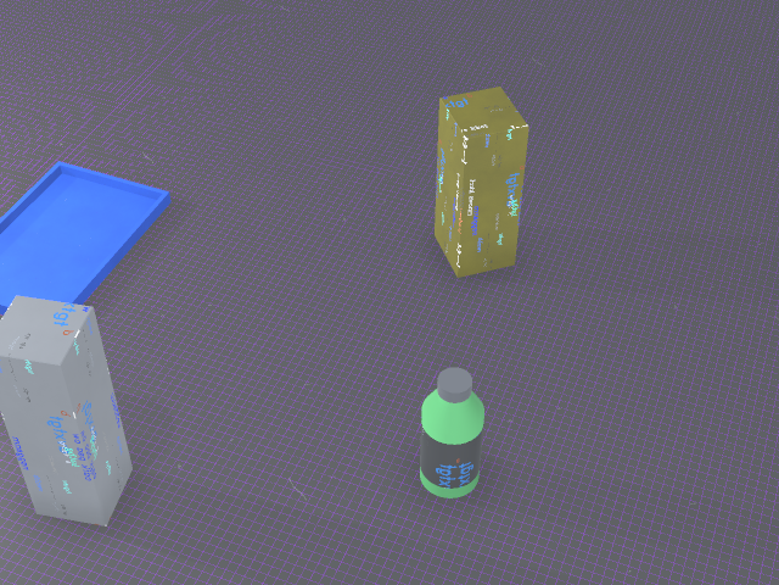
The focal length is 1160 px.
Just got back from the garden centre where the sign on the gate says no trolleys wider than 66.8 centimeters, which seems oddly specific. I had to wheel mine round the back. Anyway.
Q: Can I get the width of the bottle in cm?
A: ~5.4 centimeters
